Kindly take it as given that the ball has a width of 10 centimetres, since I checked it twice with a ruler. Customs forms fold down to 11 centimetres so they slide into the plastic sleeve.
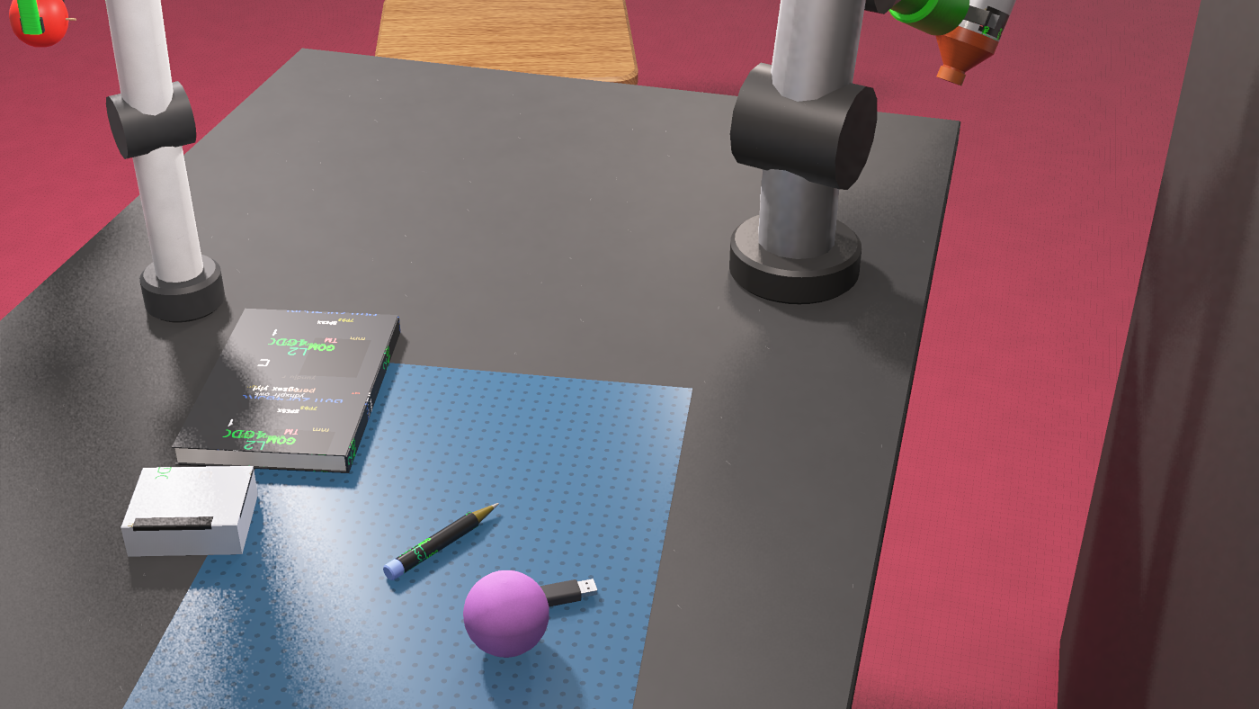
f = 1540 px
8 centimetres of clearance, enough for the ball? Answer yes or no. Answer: no
